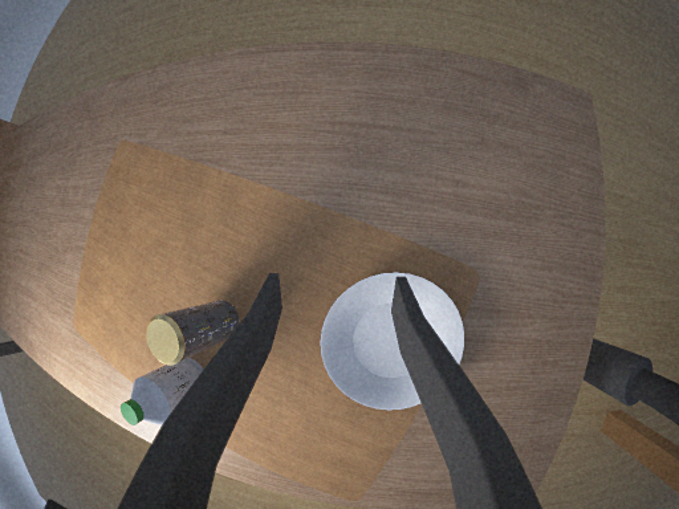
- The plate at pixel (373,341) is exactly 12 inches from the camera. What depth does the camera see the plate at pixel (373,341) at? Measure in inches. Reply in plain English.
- Measured from the camera, the plate at pixel (373,341) is 12 inches away.
